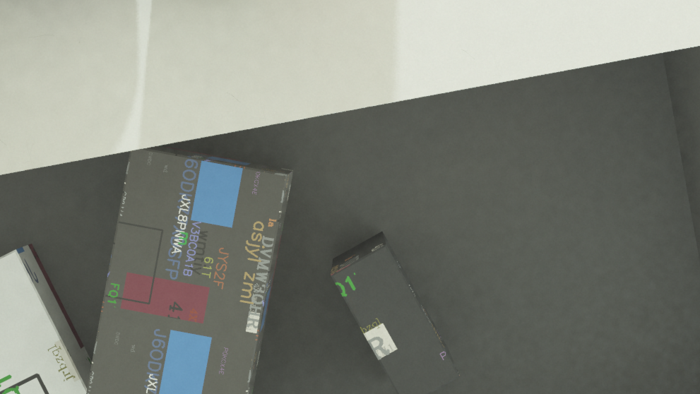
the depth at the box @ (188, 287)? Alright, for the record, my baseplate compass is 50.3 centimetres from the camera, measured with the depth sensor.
67.5 centimetres
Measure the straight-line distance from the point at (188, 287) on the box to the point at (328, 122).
11.7 centimetres
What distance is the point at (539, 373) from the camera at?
74.5 centimetres
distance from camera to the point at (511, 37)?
60 centimetres
